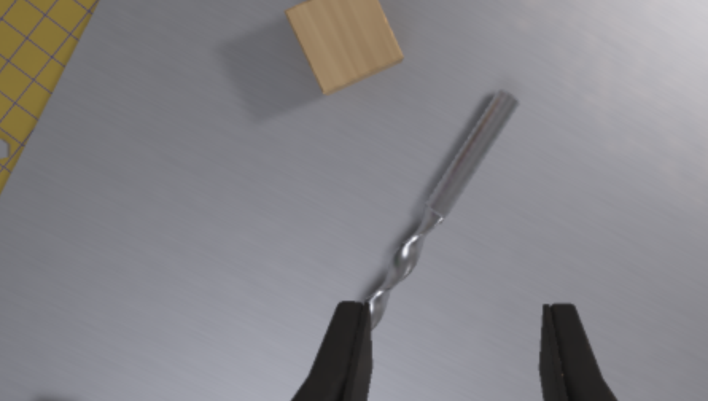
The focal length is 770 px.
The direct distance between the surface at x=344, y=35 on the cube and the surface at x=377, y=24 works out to 1 centimeter.
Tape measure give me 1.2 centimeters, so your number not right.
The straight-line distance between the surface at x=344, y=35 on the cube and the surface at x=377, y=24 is 1.2 centimeters.
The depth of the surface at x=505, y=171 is 29.8 centimeters.
